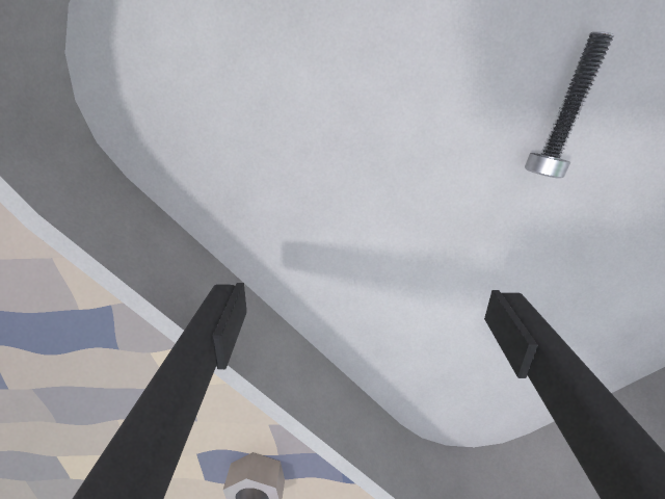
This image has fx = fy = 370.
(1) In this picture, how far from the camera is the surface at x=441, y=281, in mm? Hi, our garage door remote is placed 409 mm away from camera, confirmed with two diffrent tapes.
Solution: Around 136 mm.
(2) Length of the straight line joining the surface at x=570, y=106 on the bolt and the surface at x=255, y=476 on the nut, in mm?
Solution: Around 193 mm.
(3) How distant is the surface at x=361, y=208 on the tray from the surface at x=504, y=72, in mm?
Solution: Around 58 mm.
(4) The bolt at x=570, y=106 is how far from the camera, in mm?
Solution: Around 103 mm.
